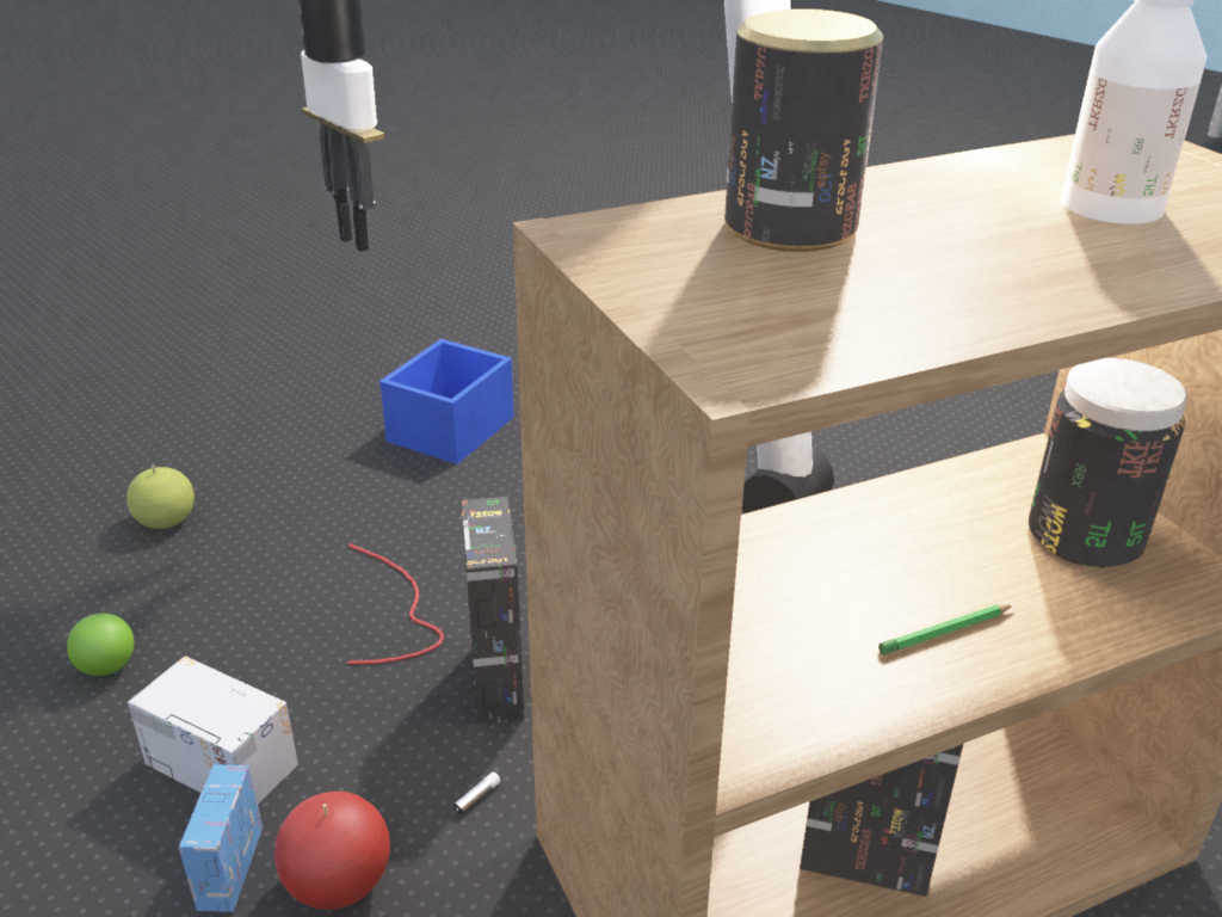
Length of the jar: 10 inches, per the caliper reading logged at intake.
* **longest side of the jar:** 10 inches
